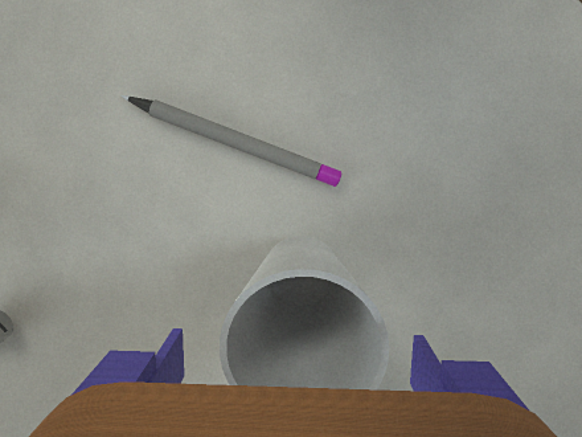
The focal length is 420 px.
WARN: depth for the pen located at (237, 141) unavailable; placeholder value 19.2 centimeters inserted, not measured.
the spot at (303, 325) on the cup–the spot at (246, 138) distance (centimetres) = 11.6
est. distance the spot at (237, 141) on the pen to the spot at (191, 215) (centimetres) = 5.7
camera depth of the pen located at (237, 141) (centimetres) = 24.8
